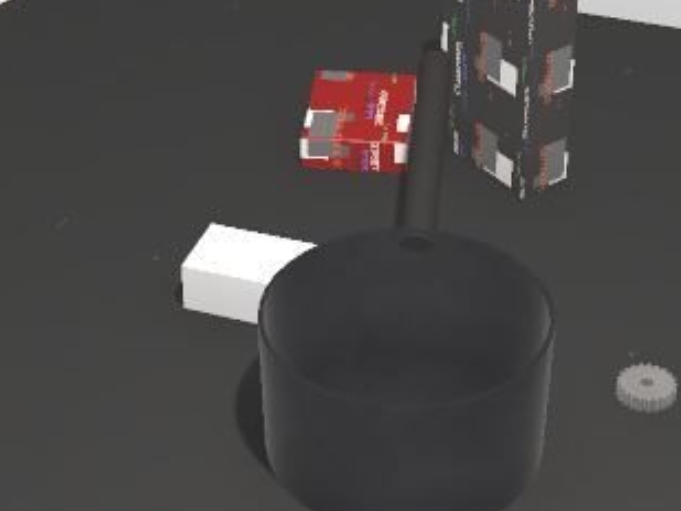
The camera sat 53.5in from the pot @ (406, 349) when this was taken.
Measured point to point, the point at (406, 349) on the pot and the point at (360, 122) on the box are 9.8in apart.
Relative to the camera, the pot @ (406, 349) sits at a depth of 53.5in.
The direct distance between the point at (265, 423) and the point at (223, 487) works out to 1.8in.
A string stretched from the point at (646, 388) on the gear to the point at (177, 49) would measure 21.9in.
